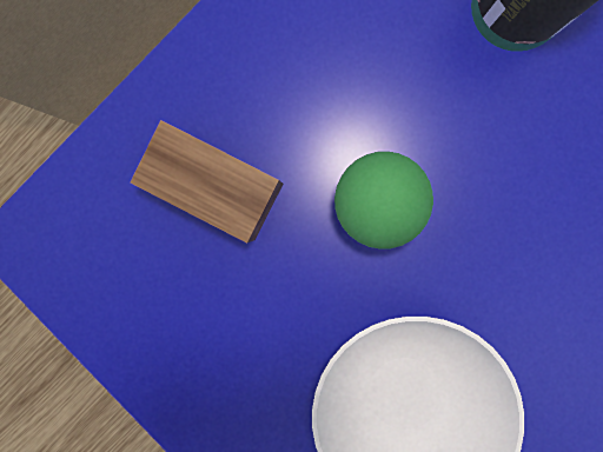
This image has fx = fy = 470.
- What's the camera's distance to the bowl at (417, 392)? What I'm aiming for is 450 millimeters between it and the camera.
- The scene depth at the bowl at (417, 392) is 353 millimeters.
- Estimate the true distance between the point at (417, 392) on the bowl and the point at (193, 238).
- Measured in 3D, the distance from the point at (417, 392) on the bowl to the point at (193, 238) is 206 millimeters.
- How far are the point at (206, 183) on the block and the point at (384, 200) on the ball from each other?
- As the crow flies, the point at (206, 183) on the block to the point at (384, 200) on the ball is 123 millimeters.
